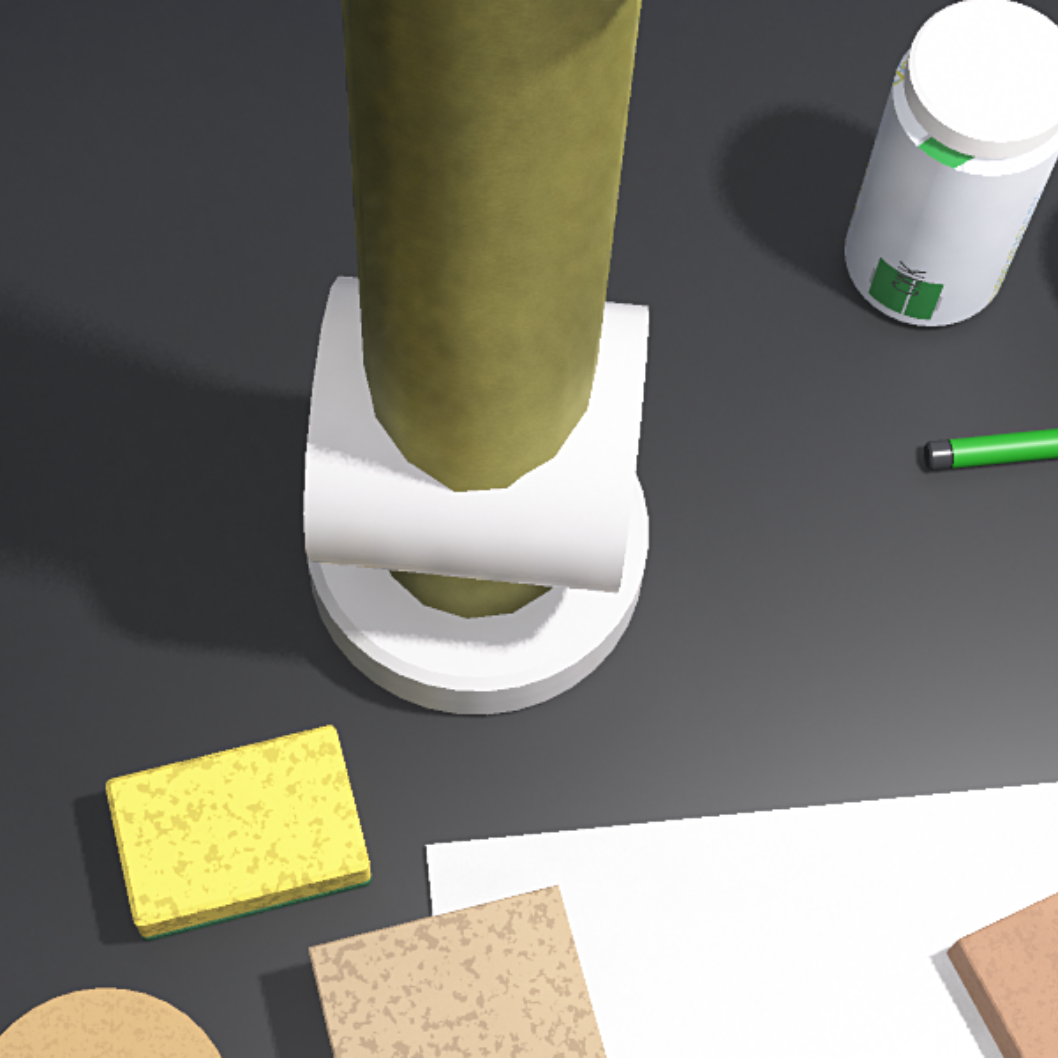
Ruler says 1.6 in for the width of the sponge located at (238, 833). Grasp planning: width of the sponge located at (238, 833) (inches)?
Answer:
1.6 in
